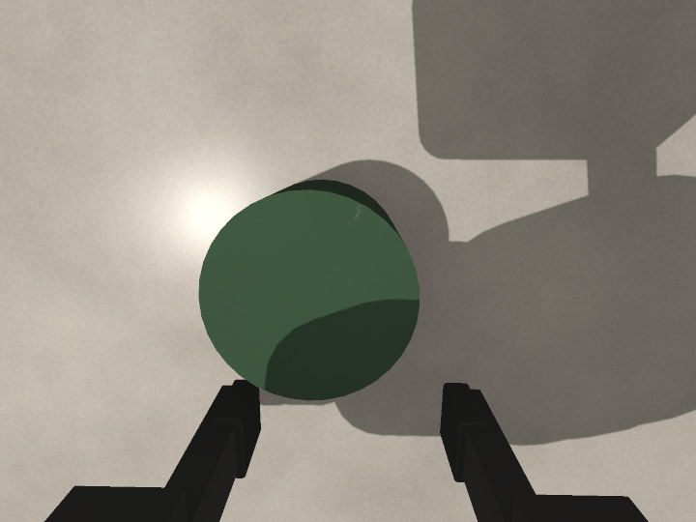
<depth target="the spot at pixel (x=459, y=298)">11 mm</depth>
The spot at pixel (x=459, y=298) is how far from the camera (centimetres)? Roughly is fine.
About 11 cm, going by the photo. Is 11 mm a typo?
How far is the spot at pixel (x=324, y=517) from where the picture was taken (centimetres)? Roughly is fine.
~13 cm
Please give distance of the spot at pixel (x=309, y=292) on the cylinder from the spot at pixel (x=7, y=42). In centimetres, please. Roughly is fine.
~9 cm
